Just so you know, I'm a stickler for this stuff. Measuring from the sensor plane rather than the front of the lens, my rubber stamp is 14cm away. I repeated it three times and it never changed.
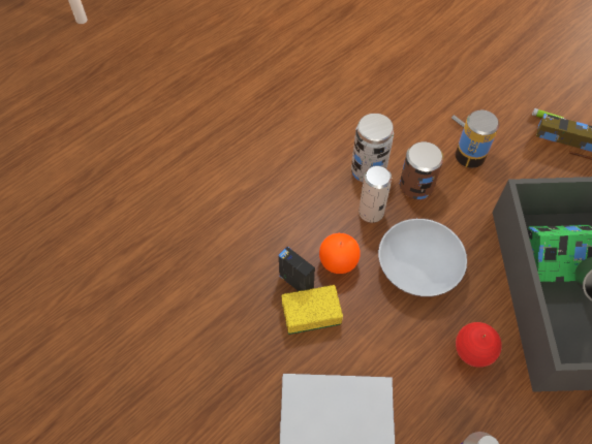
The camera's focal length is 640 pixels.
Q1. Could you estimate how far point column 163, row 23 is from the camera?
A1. 163.8cm

